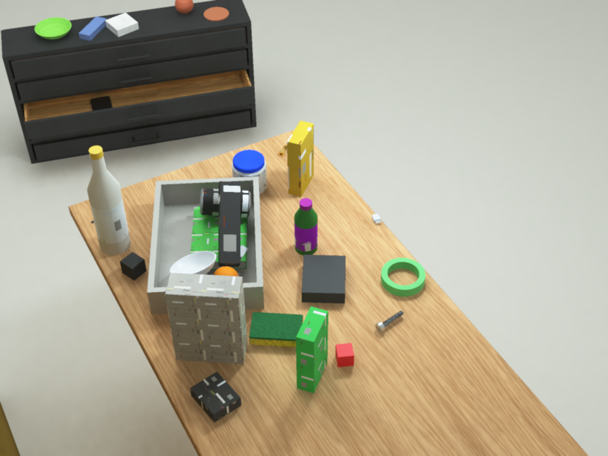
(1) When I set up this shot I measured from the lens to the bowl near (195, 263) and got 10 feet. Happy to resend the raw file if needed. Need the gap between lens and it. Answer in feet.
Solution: 10 feet
